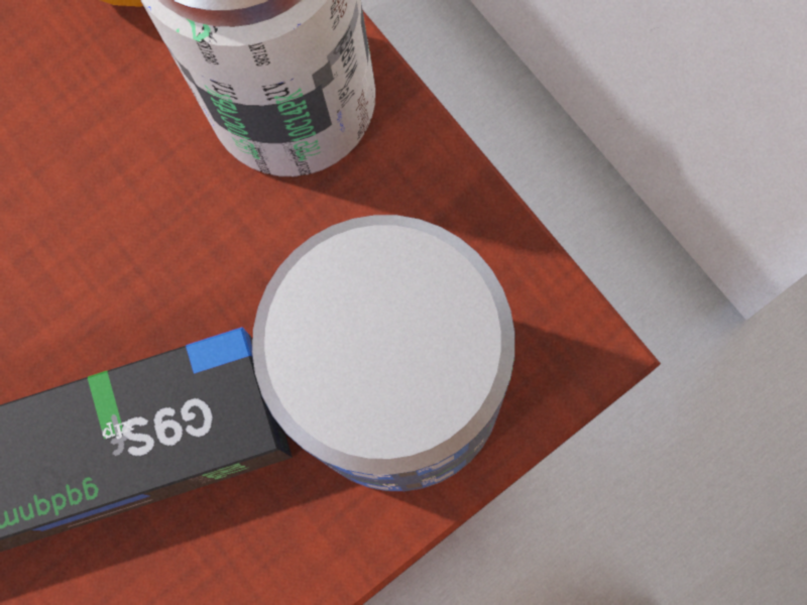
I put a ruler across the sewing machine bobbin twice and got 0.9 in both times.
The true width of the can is 2.9 in.
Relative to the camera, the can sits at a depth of 14.1 in.
